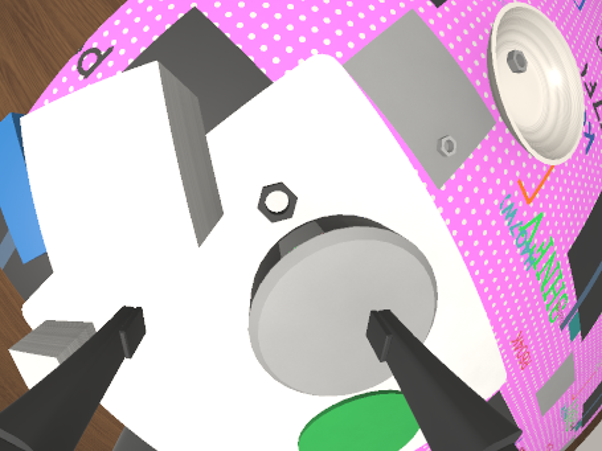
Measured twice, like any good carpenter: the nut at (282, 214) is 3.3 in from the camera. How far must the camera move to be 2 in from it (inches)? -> 1.3
